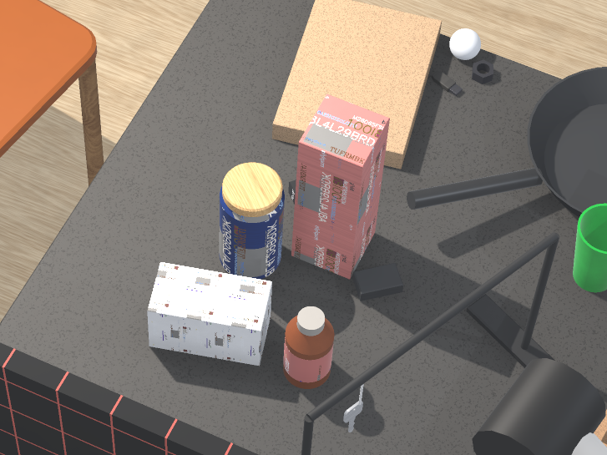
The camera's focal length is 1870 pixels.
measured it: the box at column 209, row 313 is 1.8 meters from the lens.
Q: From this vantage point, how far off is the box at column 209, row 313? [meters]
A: 1.8 meters
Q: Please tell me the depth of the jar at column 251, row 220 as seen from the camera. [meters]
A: 1.8 meters
